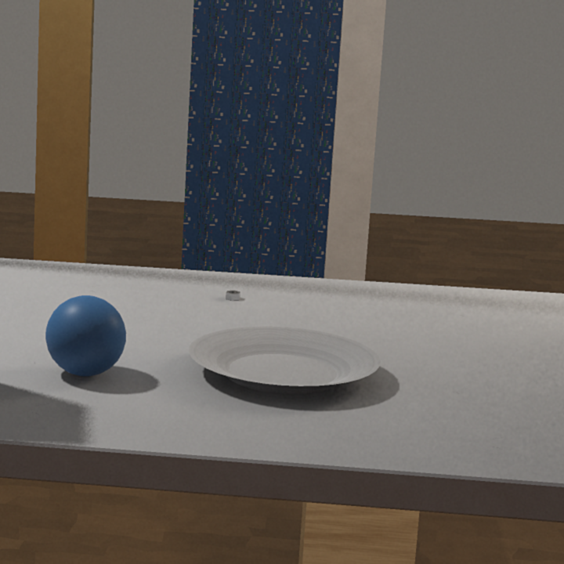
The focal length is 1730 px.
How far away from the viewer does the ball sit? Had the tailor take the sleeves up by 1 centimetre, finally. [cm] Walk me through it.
Actual span ≈ 6.5 cm
Opposite edges: (45, 336), (125, 336)
Span in the image = 125 − 45 = 80 px
Distance = focal length × actual span / span in the image = 1730 × 6.5 / 80 = 140.6 cm
